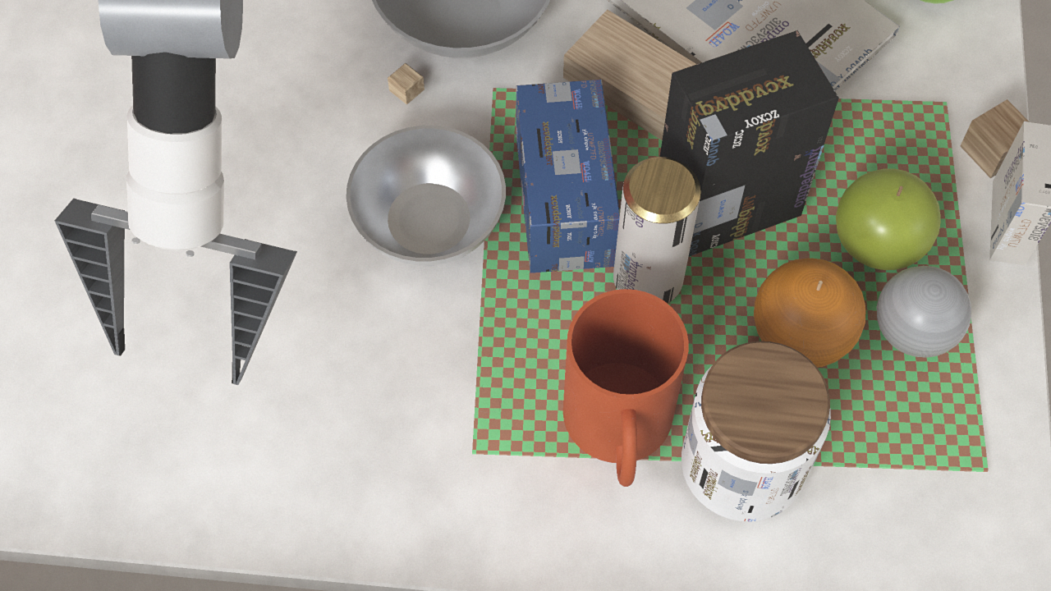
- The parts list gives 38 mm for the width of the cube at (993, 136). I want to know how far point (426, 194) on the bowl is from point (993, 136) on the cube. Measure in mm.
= 480
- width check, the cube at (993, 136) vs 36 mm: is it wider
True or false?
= True.
